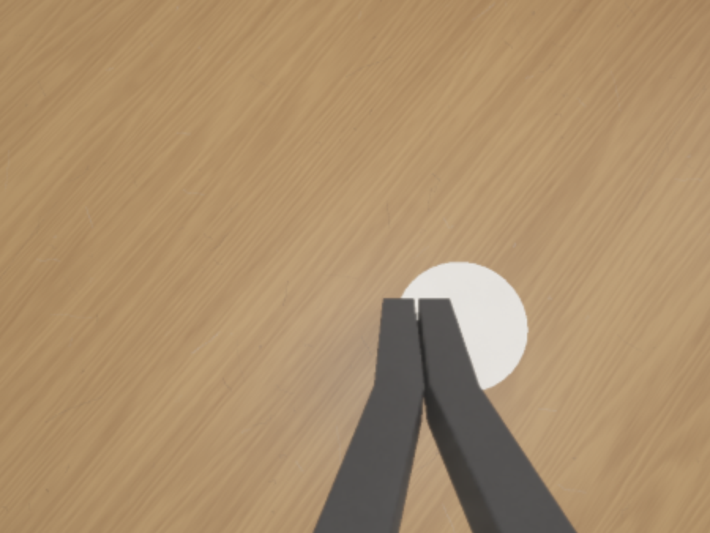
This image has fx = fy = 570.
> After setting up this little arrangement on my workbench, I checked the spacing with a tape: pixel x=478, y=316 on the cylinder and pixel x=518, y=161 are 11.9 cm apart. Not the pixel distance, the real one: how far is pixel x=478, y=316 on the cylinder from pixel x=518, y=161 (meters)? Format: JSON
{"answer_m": 0.119}
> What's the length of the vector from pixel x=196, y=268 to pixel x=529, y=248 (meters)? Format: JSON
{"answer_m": 0.19}
